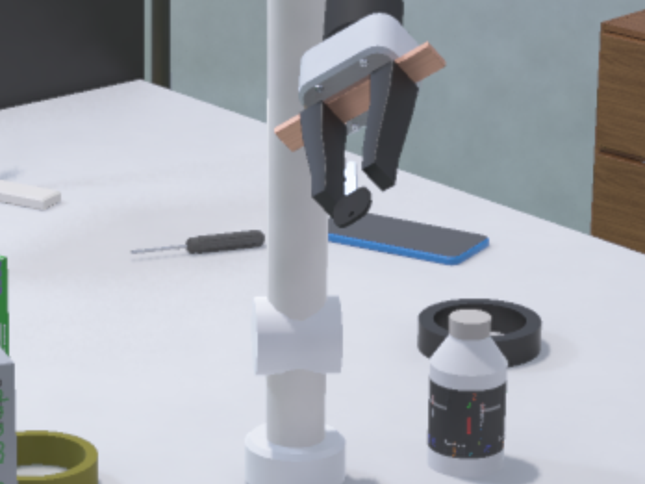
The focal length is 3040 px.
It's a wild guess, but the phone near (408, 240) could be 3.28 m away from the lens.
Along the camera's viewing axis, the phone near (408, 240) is 2.7 m out.
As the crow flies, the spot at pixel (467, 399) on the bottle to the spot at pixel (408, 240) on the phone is 0.52 m.
